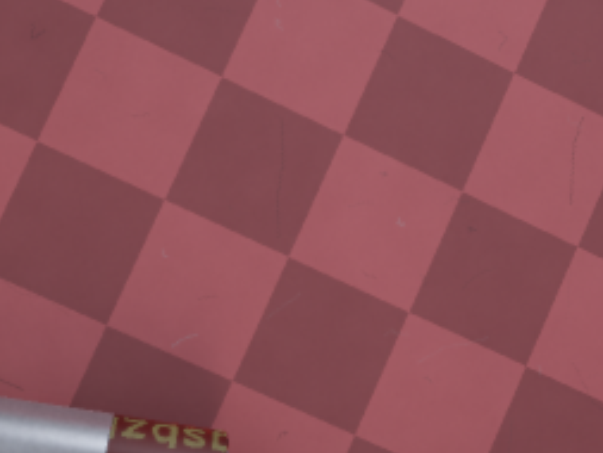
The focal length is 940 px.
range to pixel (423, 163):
151 mm
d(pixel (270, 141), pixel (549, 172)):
46 mm
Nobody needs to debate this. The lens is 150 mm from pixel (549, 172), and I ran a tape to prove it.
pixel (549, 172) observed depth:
150 mm
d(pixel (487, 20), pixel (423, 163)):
25 mm
